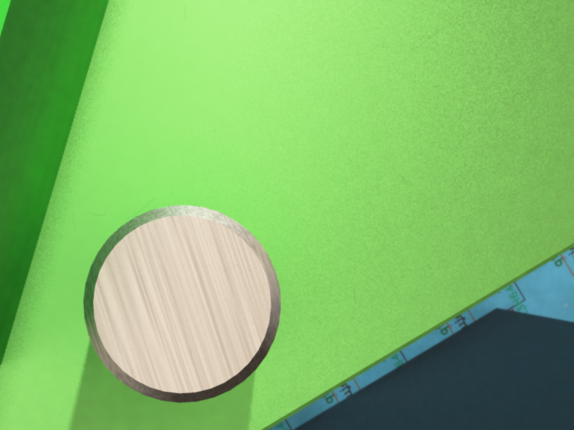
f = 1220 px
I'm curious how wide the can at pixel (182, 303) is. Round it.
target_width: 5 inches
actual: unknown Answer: 3 inches
